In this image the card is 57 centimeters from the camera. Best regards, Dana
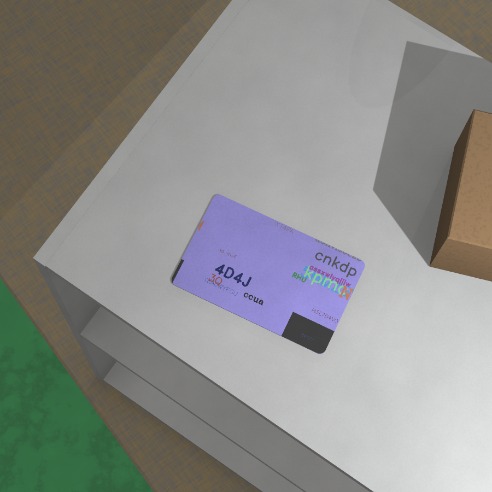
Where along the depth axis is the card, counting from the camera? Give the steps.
Depth ≈ 57.0 cm (your figure)
So the depth is 57.0 cm.
